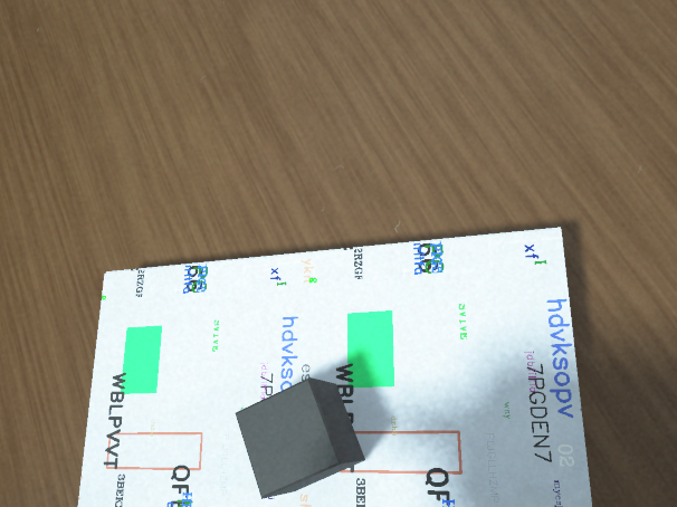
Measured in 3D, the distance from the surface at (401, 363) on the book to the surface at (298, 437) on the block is 43 mm.
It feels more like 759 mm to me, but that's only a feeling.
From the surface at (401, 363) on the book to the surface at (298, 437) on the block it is 43 mm.
